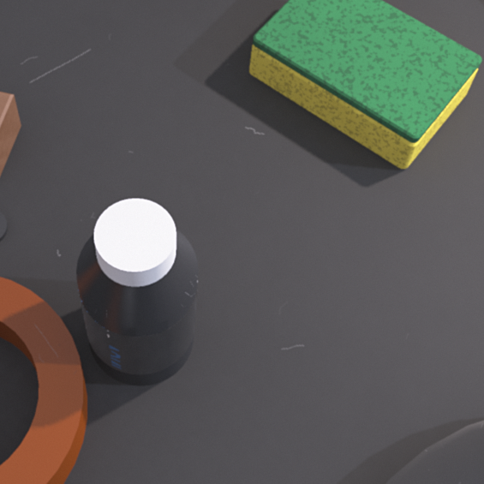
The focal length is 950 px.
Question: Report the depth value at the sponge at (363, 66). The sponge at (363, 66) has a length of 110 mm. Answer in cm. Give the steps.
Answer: Actual span = 11.0 cm (your figure)
Edge pixels: (279, 10), (447, 117)
Apparent span = sqrt((447 - 279)**2 + (117 - 10)**2) = 199 px
Depth = focal length * actual span / apparent span = 950 * 11.0 / 199 = 52.5 cm
